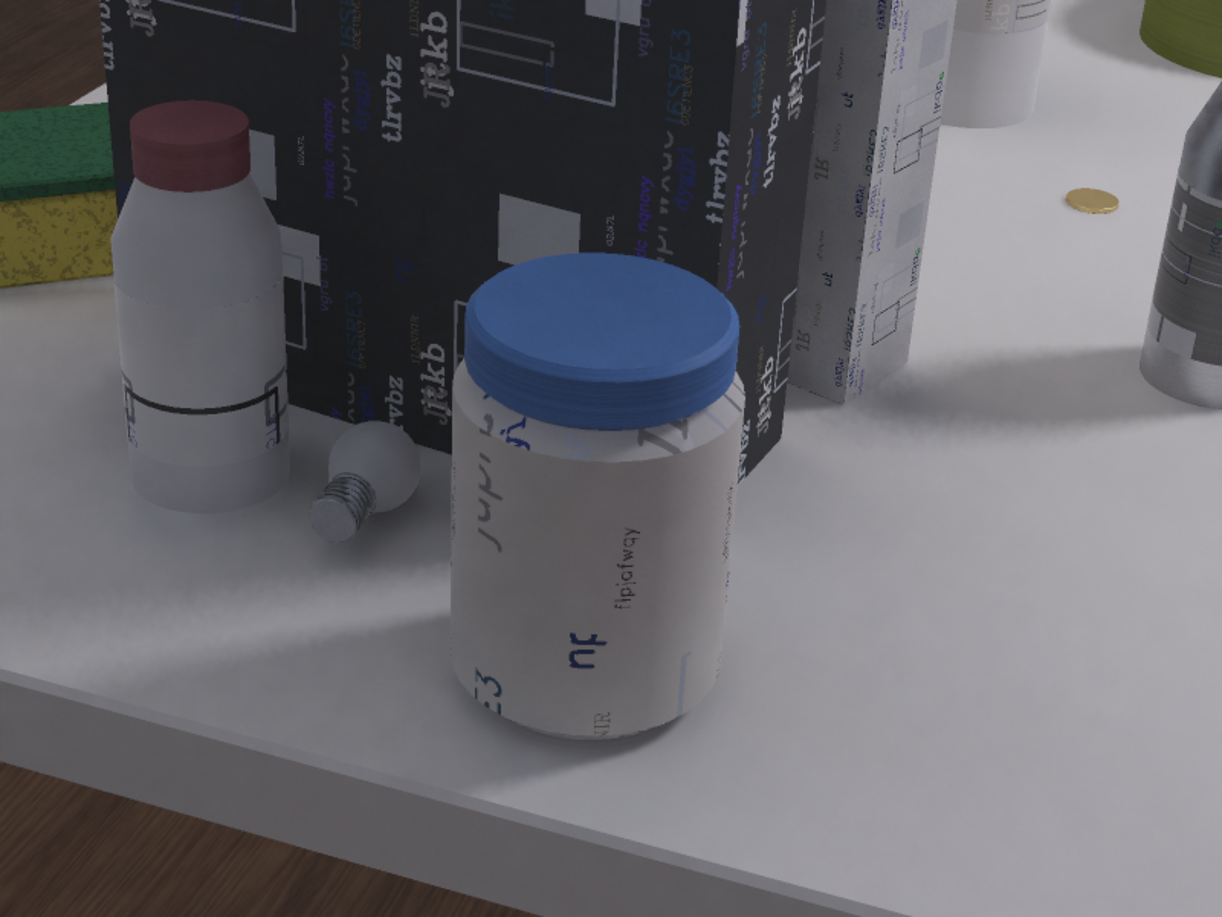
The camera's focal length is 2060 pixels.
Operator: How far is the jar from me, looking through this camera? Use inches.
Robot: 17.5
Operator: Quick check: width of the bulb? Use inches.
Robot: 0.9
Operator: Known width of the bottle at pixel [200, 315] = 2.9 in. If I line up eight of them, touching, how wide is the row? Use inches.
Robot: 23.2
